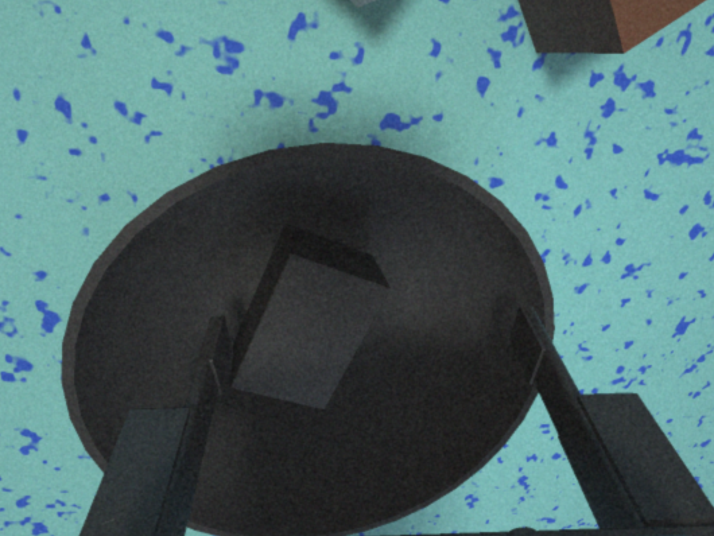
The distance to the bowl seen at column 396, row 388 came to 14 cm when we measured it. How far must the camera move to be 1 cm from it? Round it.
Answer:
13 cm
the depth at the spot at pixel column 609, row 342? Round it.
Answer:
~16 cm
